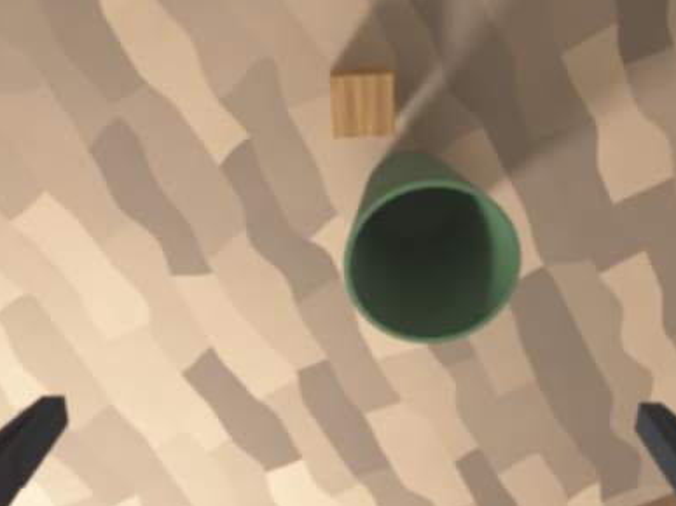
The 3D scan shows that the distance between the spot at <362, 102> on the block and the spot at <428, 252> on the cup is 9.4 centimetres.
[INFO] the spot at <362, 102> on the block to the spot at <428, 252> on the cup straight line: 9.4 centimetres
